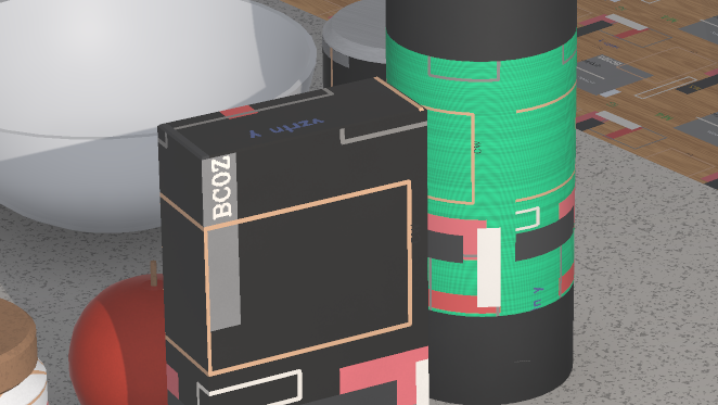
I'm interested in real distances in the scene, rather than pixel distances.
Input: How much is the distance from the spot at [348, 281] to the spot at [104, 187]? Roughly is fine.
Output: 0.3 m
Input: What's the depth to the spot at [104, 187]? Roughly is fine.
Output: 1.6 m
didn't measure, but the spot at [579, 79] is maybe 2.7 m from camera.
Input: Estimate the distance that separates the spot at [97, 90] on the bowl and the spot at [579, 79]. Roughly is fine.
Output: 2.1 m
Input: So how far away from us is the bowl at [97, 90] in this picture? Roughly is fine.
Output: 1.7 m
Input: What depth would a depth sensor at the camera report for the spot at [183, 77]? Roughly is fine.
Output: 1.7 m
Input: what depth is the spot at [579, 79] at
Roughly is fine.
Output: 3.8 m
